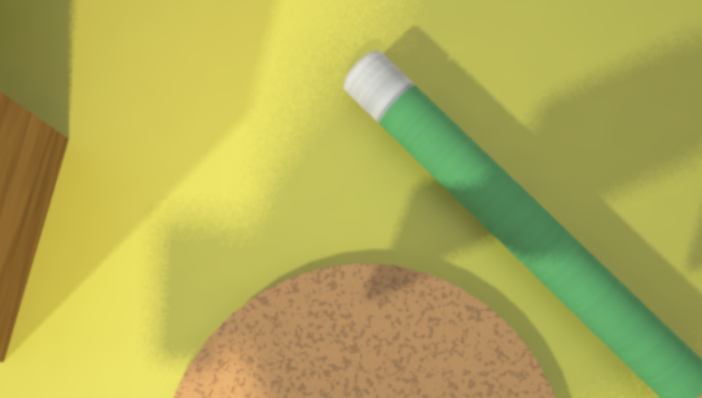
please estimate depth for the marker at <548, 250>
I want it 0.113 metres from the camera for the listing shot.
The marker at <548, 250> sits about 0.15 metres away.
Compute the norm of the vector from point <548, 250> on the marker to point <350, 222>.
Around 0.052 metres.
